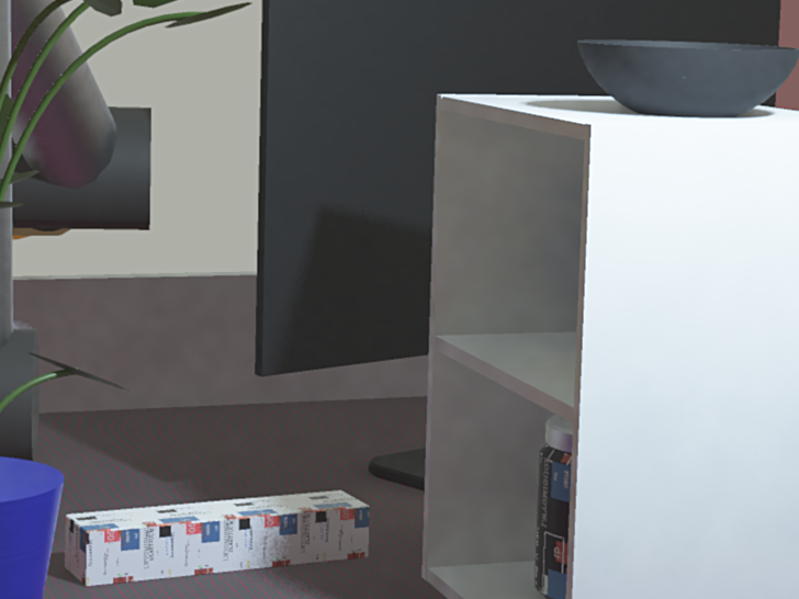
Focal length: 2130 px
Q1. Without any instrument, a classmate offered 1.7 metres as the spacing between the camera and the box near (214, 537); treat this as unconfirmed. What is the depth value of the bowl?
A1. approx. 1.15 metres

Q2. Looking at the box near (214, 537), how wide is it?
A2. approx. 0.047 metres

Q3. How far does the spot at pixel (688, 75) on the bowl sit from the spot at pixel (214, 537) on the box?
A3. approx. 0.442 metres

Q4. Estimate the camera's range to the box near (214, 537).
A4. approx. 1.356 metres

